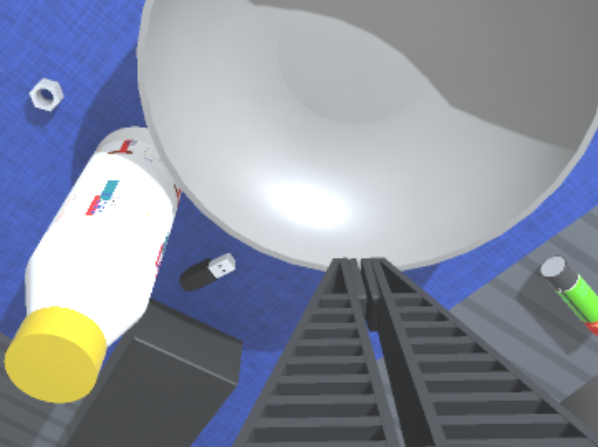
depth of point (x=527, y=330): 38.3cm
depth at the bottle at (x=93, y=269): 22.9cm
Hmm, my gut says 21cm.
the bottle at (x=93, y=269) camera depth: 22.9cm
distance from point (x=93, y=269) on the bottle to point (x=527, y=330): 25.4cm
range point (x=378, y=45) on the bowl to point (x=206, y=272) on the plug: 14.6cm
